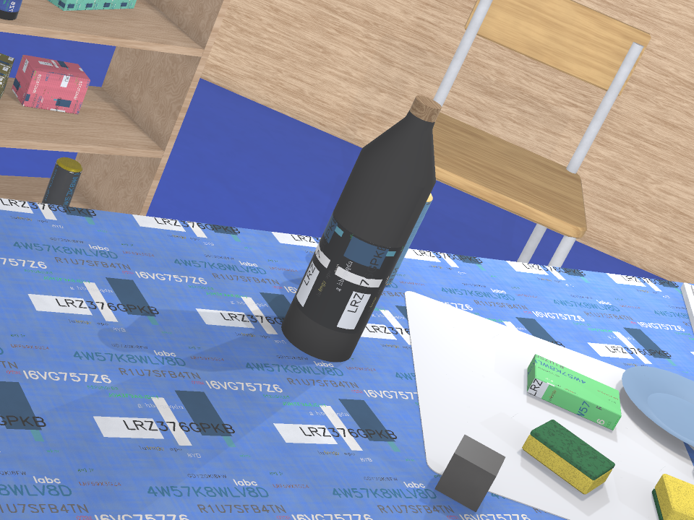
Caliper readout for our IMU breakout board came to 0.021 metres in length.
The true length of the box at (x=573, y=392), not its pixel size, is 0.12 metres.
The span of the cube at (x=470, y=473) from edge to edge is 0.05 metres.
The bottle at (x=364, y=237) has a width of 0.09 metres.
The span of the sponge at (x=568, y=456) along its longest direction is 0.1 metres.
